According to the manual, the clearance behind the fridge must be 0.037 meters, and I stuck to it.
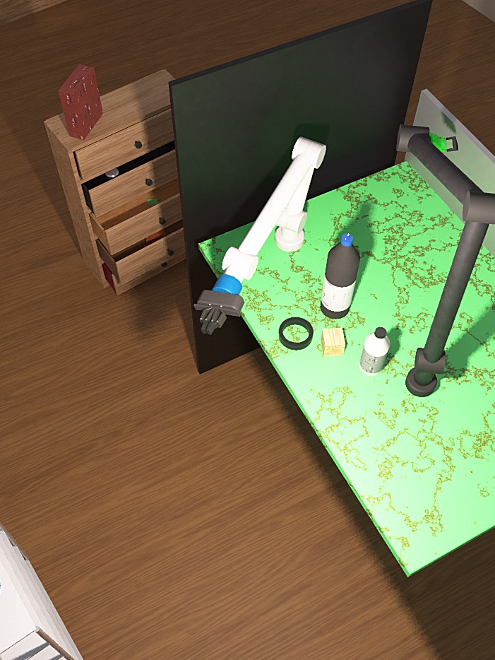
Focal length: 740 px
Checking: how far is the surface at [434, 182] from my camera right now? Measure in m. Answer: Close to 2.41 meters.
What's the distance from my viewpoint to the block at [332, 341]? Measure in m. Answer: It's 2.04 meters away.
